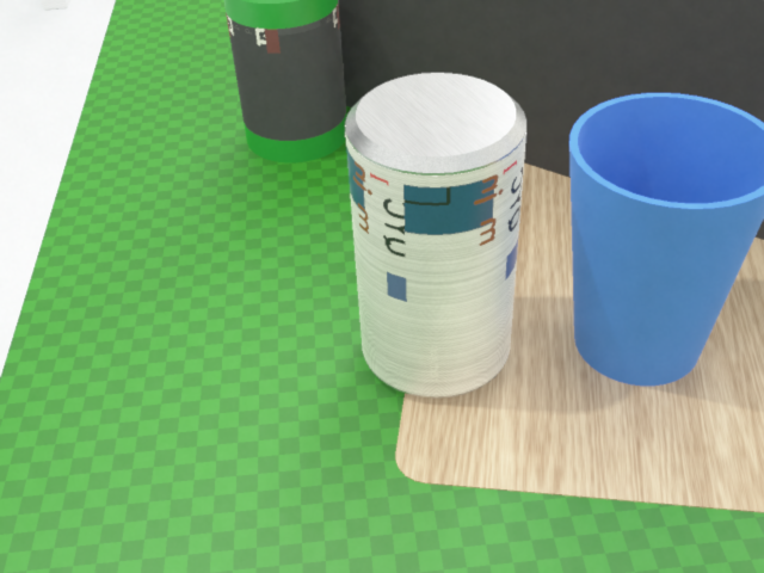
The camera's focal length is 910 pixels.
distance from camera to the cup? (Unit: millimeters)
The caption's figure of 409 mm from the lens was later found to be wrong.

330 mm

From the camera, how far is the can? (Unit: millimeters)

325 mm

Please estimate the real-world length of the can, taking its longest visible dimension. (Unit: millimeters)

132 mm

